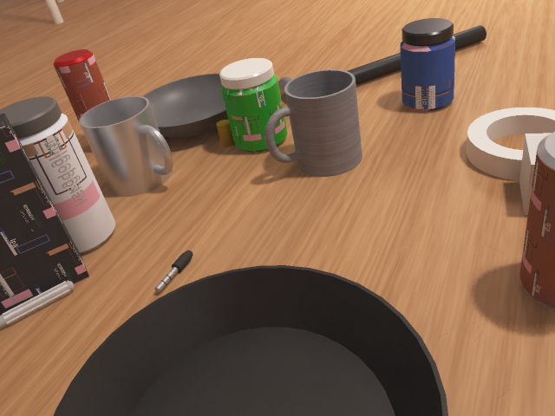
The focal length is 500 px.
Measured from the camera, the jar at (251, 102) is 59.7 centimetres away.
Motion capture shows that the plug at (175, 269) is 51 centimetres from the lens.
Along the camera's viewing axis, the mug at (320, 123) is 57.3 centimetres out.
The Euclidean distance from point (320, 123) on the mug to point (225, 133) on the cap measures 18.5 centimetres.
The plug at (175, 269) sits 51 centimetres from the camera.
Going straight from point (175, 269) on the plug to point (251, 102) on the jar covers 25.1 centimetres.
